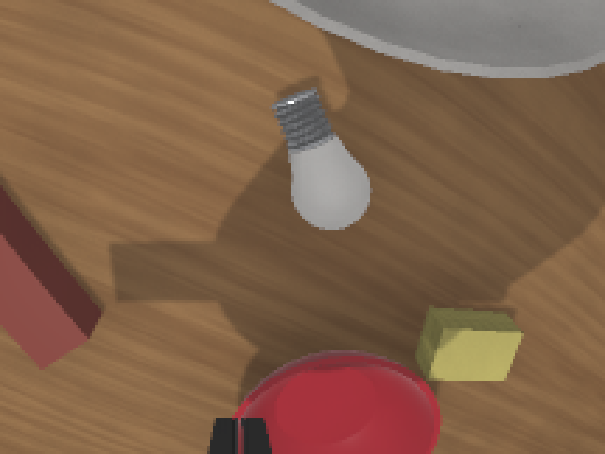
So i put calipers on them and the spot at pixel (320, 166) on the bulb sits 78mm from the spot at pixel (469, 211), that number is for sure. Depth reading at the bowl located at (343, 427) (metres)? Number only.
0.224
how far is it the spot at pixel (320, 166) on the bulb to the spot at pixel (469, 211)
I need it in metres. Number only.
0.078
